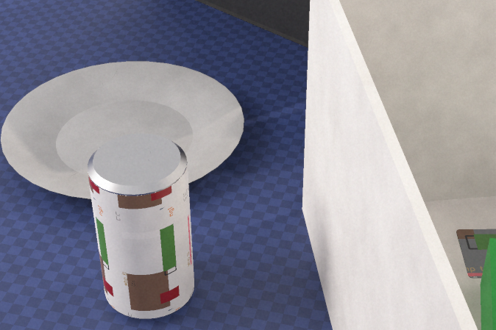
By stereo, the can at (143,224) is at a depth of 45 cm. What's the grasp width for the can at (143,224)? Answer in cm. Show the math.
Distance from the camera ≈ 45.0 cm (your figure)
Opposite edges: (95, 229), (190, 223)
Apparent size = √((190 − 95)² + (229 − 223)²) = 95 px
Focal length ≈ 930 px
True size = distance from the camera × apparent size / focal length = 45.0 × 95 / 930 = 4.6 cm
